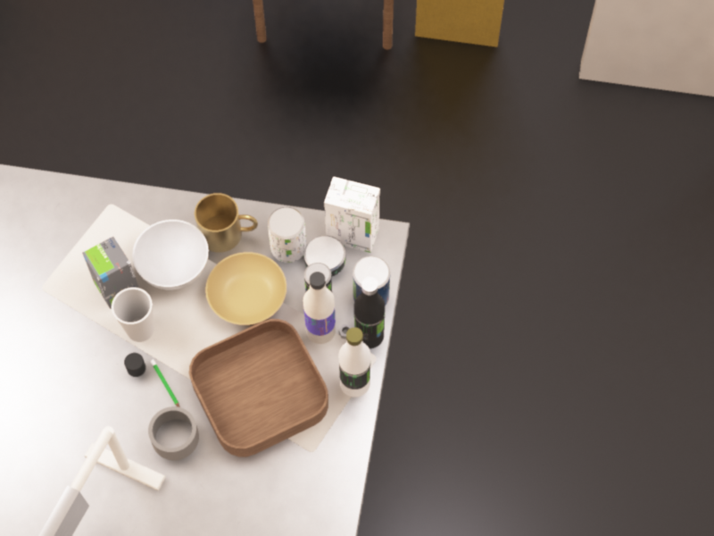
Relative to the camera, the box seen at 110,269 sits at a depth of 265 cm.
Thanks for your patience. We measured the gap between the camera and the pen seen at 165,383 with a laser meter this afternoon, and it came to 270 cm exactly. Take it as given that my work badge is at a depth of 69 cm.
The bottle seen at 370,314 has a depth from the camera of 261 cm.
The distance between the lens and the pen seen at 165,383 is 270 cm.
